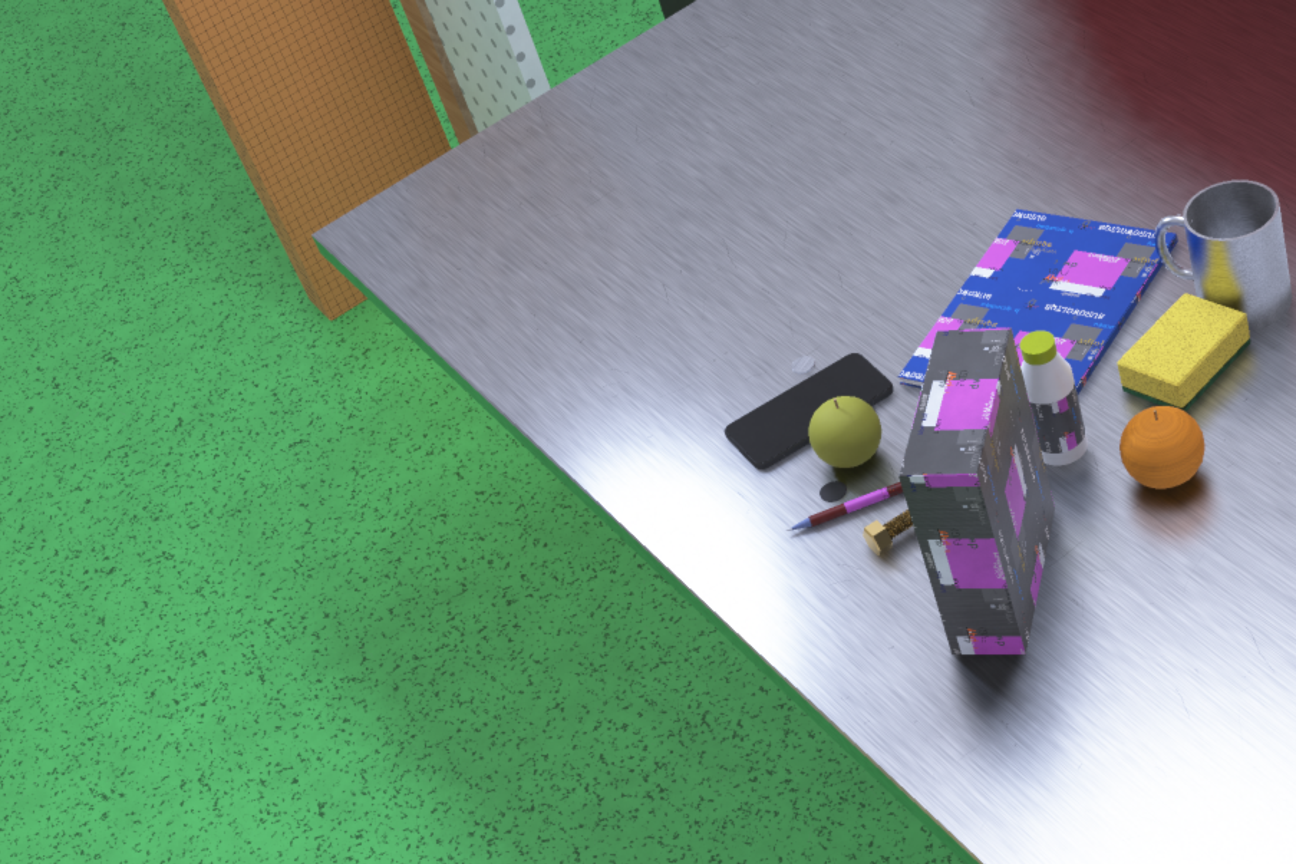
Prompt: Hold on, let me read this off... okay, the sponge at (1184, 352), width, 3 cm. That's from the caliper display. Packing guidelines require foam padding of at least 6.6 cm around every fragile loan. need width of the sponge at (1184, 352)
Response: 3 cm

